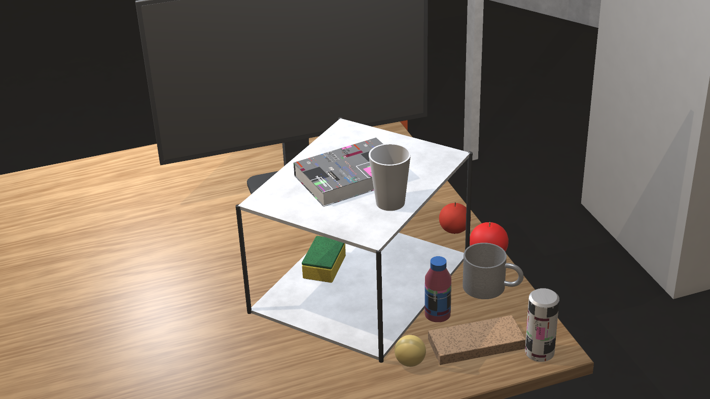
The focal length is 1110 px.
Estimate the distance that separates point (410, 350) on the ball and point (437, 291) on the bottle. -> 0.15 m
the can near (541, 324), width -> 0.05 m
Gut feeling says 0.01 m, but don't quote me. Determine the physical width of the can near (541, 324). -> 0.05 m
